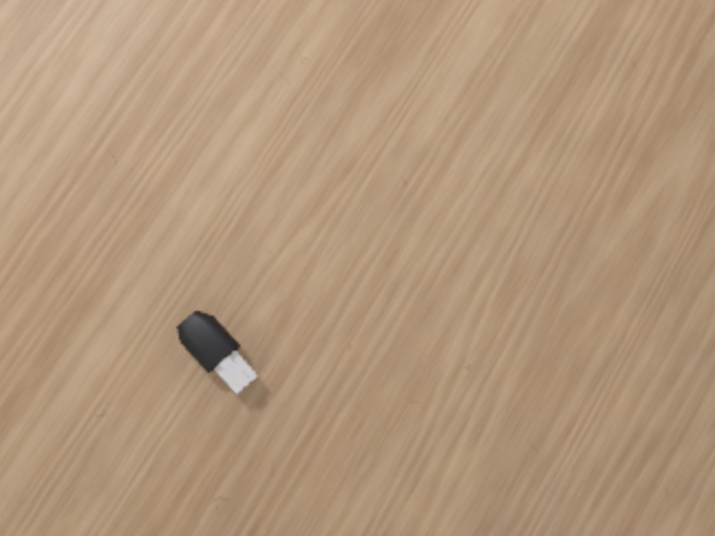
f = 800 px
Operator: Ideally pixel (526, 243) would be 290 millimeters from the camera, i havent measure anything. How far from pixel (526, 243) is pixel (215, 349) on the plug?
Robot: 151 millimeters
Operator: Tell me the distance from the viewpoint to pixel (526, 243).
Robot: 382 millimeters
